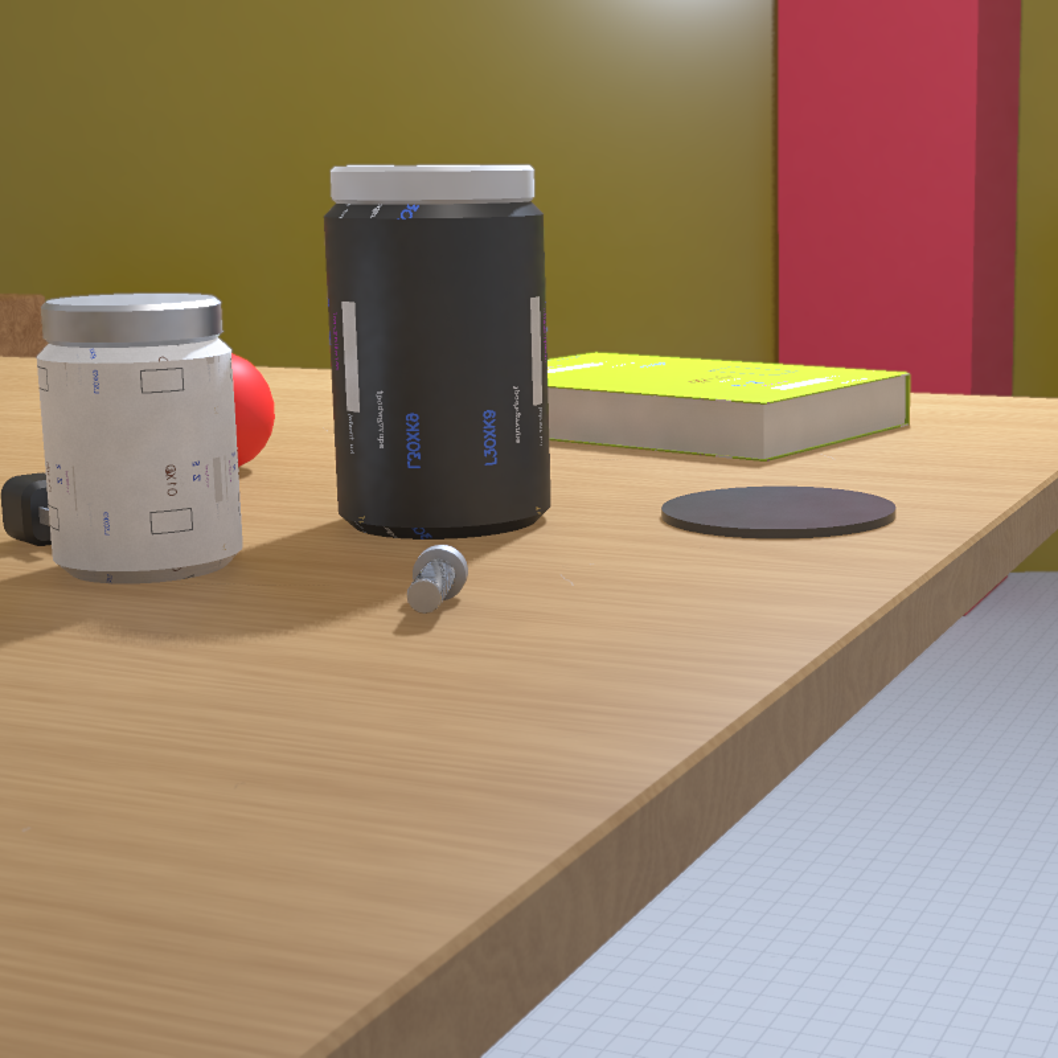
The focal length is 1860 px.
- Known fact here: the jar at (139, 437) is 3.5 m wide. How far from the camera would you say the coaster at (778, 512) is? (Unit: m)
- Its depth is about 0.785 m.
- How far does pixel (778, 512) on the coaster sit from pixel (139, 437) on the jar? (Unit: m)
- 0.263 m
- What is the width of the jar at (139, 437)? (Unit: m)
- 3.5 m can't be right. It looks like about 0.067 m.
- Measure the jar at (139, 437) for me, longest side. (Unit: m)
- It measures roughly 0.104 m.
